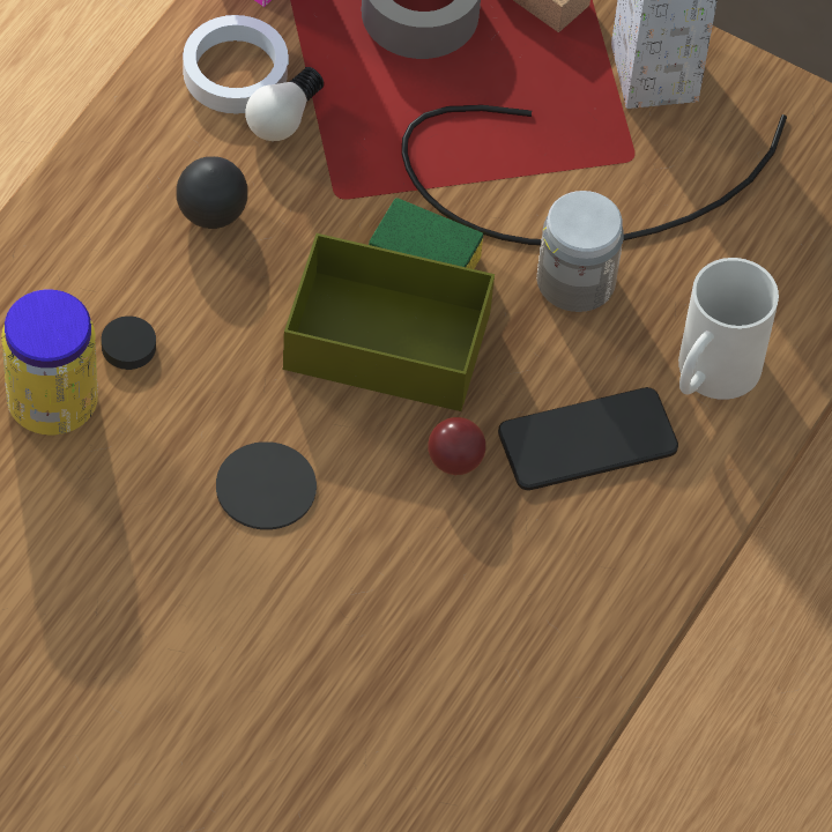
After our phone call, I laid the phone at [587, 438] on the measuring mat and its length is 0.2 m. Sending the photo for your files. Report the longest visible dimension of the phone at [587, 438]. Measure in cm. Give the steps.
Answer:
Real size ~ 20.0 cm (your figure)
Answer: 20.0 cm
